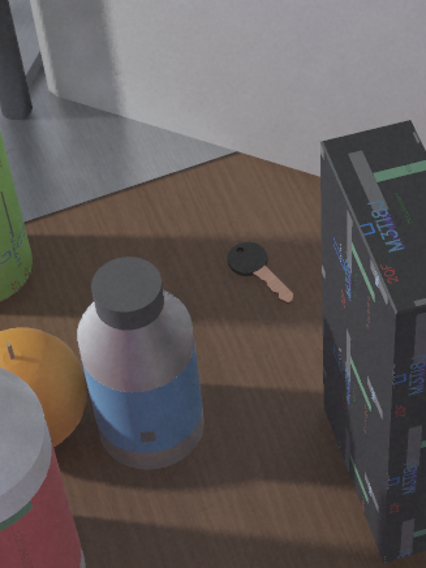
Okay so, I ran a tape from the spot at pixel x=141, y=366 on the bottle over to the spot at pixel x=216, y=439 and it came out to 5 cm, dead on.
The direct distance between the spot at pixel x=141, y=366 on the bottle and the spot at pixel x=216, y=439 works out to 5 cm.
